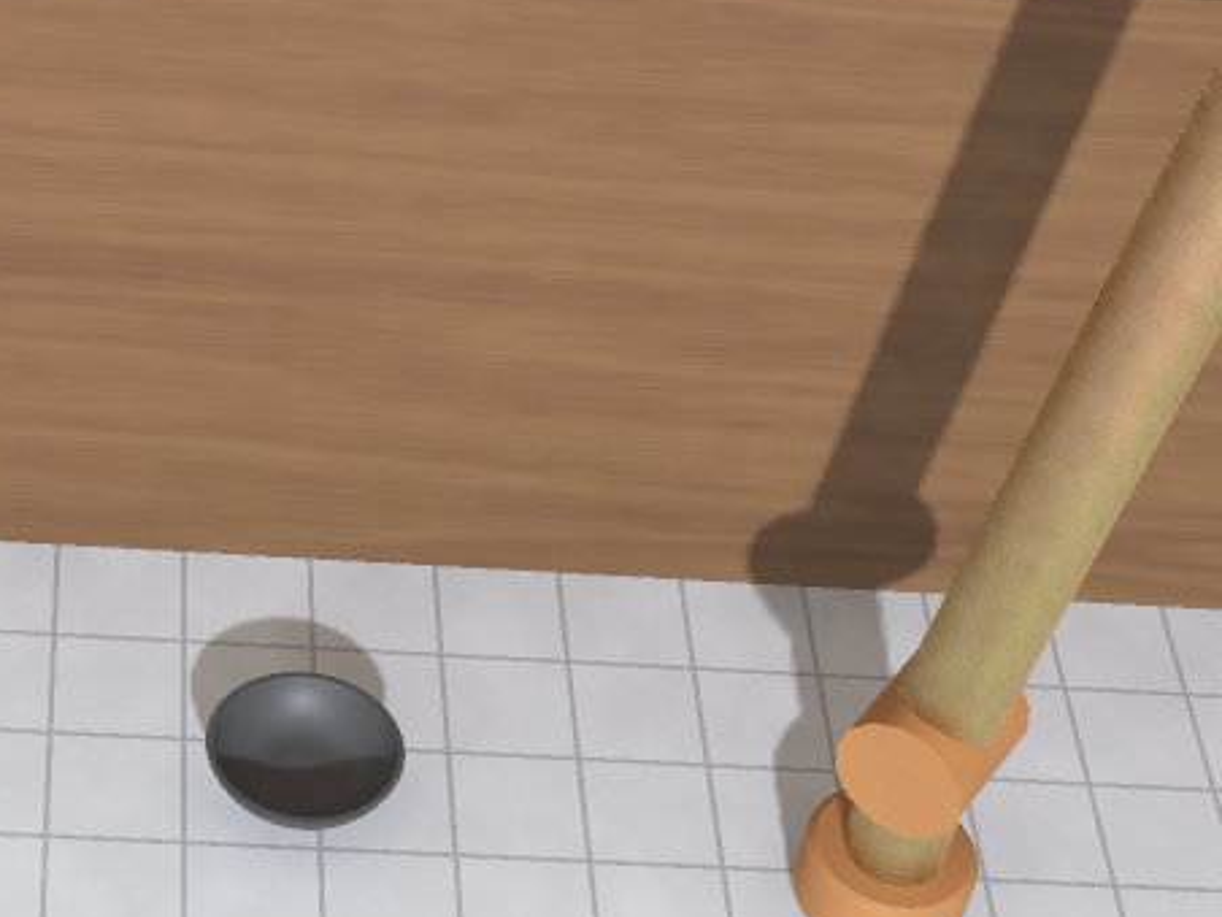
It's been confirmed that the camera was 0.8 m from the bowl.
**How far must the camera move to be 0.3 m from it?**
0.5 m.

